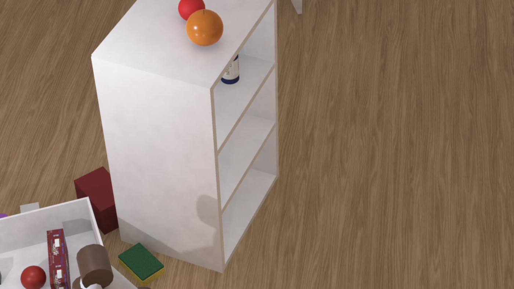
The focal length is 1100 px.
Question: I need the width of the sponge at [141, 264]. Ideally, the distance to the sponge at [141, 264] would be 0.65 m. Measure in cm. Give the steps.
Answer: Depth ≈ 268.5 cm
Endpoints: (130, 275), (151, 254)
Size in the image = sqrt((151 - 130)^2 + (275 - 254)^2) = 30 px
Real size = depth * size in the image / focal length = 268.5 * 30 / 1100 = 7.3 cm
